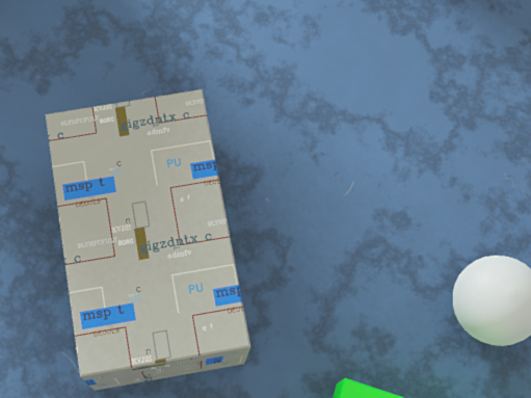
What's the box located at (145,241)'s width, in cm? About 7.4 centimetres across.
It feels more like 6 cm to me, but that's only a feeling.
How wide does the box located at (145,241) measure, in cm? Just about 7.4 centimetres.
